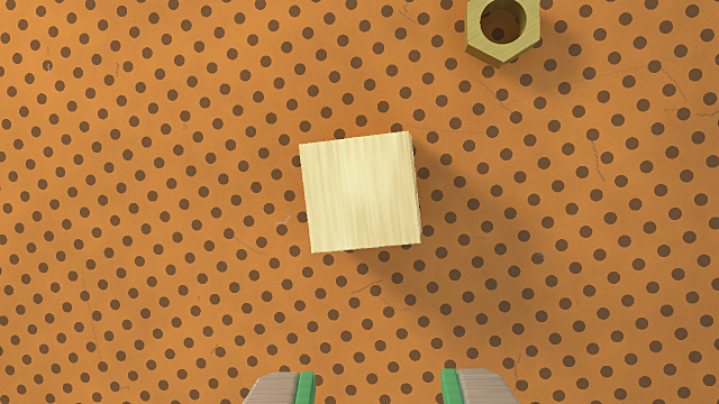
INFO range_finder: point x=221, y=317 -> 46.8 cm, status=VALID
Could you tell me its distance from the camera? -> 46.8 cm
